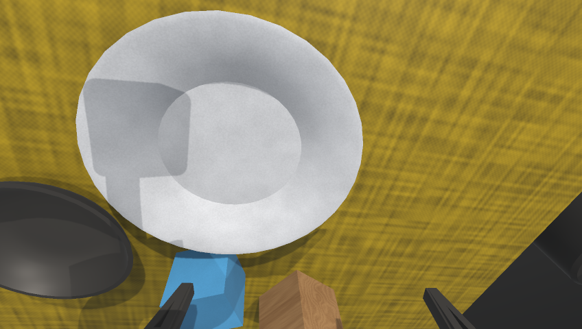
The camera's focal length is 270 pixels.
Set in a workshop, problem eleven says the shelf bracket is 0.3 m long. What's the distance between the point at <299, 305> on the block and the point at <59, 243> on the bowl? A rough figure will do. About 0.17 m.
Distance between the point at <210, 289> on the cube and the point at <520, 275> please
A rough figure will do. Somewhere around 2.47 m.
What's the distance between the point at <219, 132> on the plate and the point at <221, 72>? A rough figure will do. About 0.03 m apart.
